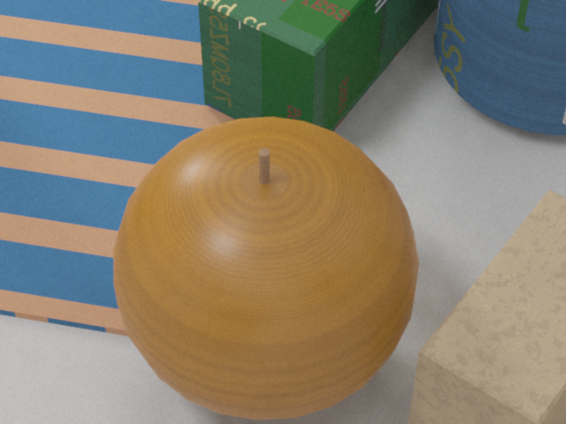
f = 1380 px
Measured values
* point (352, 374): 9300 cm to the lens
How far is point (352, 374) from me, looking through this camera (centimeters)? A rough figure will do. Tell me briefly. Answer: It looks closer to 33 cm, so I'd double-check that 9300 cm.
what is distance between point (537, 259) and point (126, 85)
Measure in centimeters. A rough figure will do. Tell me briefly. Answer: ~15 cm
